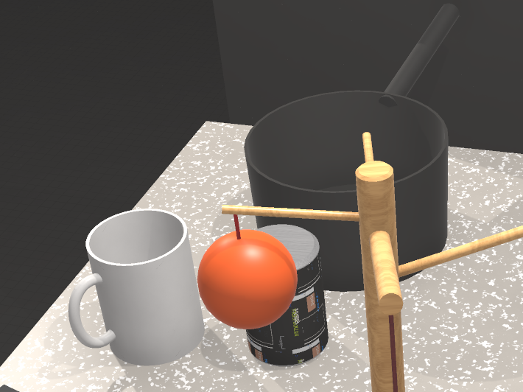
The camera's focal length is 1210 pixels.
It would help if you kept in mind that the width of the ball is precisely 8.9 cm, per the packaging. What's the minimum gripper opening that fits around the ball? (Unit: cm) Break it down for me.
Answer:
Physical span = 8.9 cm (from the question)
So the width is 8.9 cm.
